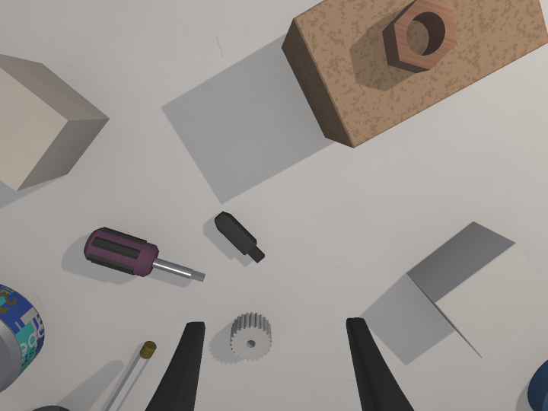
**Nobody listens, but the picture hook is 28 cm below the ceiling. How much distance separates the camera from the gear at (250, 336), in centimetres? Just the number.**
25.6

